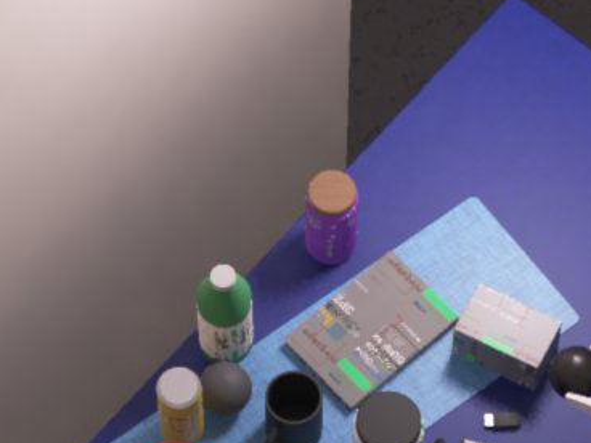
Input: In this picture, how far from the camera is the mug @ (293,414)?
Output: Approximately 4.1 metres
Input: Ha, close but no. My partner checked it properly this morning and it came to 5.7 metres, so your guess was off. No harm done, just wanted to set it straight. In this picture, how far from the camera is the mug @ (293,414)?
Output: 5.7 metres
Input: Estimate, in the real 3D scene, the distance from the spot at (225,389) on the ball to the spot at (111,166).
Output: Approximately 0.6 metres
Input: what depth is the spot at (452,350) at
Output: Approximately 5.7 metres
